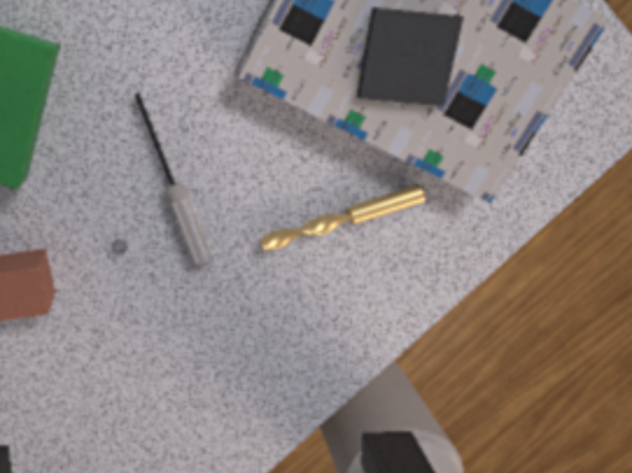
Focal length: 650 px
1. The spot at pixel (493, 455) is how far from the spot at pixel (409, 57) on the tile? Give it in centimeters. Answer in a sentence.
The distance from the spot at pixel (409, 57) on the tile to the spot at pixel (493, 455) is 128 cm.
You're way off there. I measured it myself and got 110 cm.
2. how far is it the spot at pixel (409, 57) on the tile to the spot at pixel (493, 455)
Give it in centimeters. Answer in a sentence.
Measured in 3D, the distance from the spot at pixel (409, 57) on the tile to the spot at pixel (493, 455) is 110 cm.
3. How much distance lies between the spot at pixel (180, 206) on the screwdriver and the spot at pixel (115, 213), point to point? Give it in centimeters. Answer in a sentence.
The vector from the spot at pixel (180, 206) on the screwdriver to the spot at pixel (115, 213) has a length of 4 cm.
